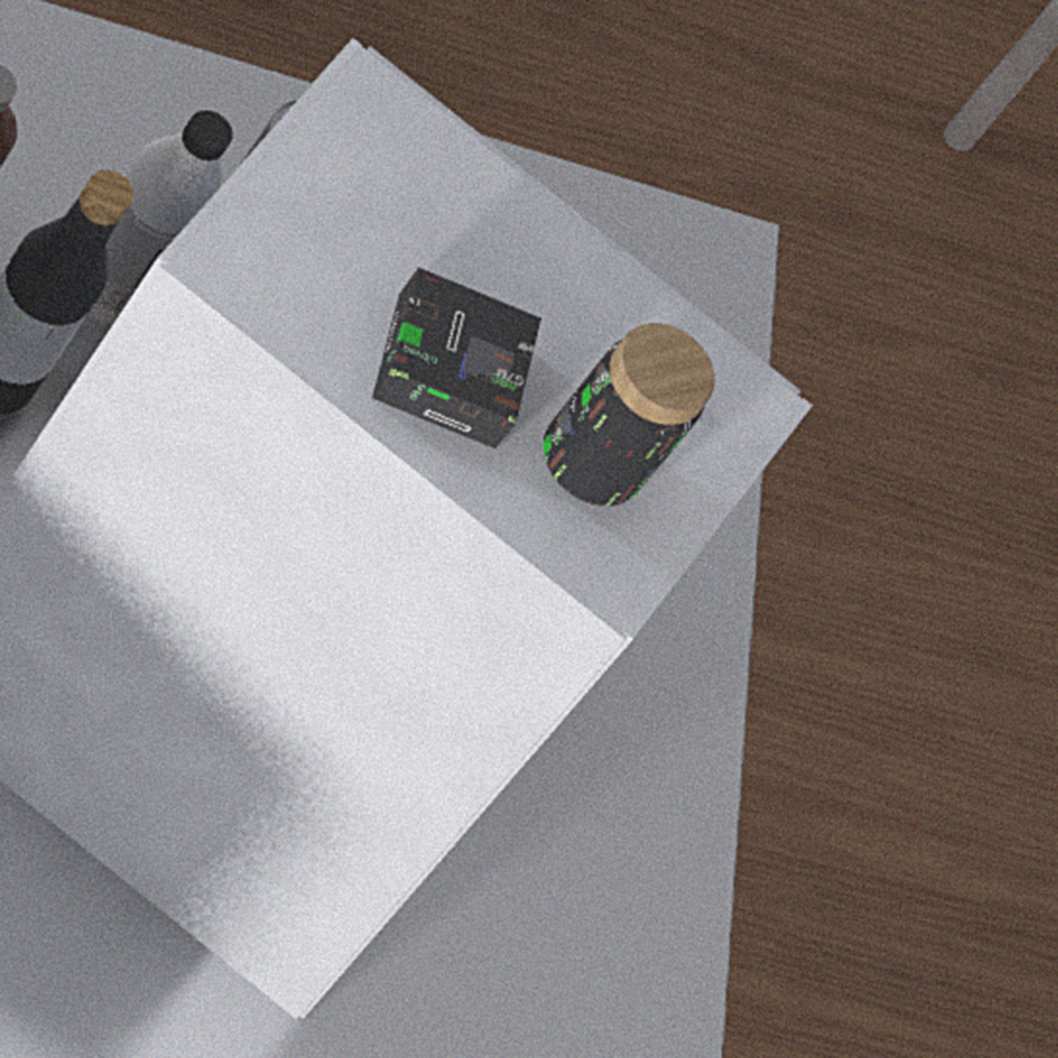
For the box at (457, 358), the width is 0.08 m.
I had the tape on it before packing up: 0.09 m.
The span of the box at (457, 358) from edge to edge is 0.09 m.
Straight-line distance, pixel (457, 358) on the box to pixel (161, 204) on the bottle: 0.59 m.
